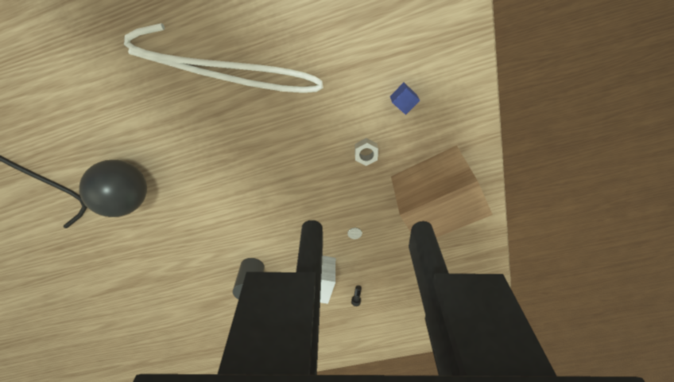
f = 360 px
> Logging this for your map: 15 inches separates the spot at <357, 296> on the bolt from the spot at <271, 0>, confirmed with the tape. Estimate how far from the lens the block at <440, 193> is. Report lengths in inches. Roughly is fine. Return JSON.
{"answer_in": 14}
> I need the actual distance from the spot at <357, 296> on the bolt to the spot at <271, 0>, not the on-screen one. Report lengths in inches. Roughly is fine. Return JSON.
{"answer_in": 15}
